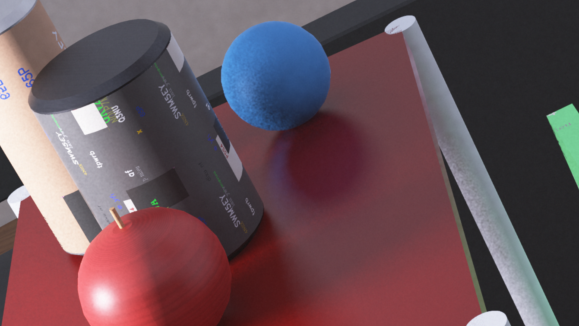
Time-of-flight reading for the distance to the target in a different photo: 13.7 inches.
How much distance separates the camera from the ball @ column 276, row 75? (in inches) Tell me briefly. Roughly 36.7 inches.
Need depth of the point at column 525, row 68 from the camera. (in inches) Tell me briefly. Close to 99.6 inches.
